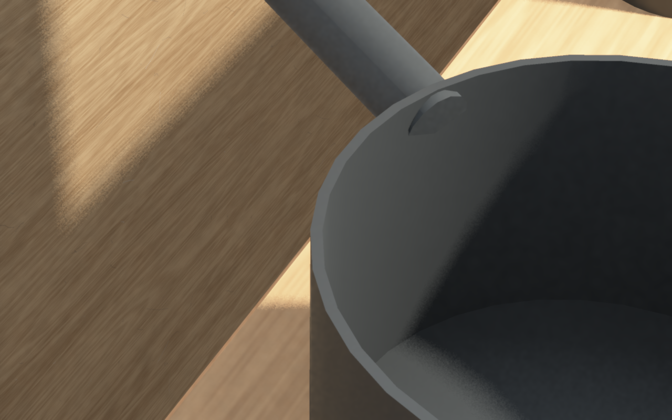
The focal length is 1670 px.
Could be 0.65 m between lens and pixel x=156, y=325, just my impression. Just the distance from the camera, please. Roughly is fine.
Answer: 1.13 m
